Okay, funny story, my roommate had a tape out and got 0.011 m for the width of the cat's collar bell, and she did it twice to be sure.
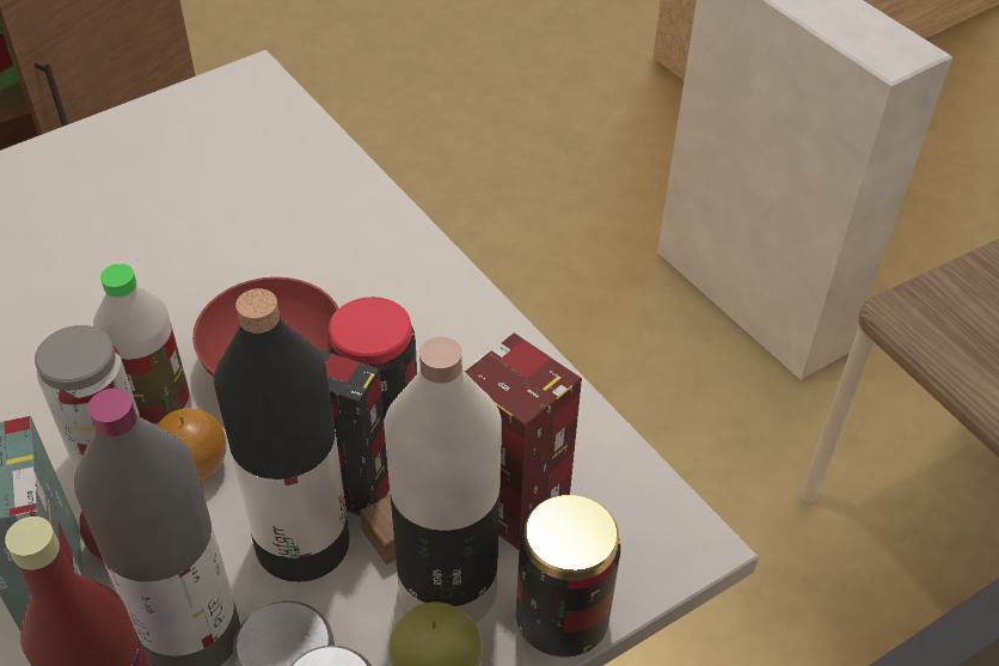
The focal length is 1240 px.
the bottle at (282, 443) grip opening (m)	0.084
